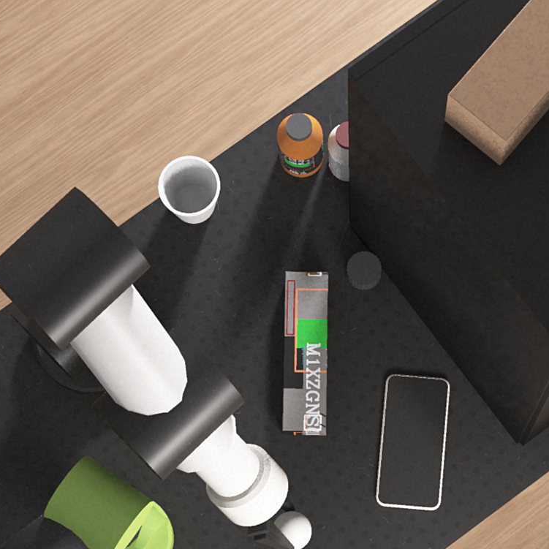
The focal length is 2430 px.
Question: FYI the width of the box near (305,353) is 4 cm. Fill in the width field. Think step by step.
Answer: Actual size = 4.0 cm (from the question)
There's nothing to calculate: the width is 4.0 cm.
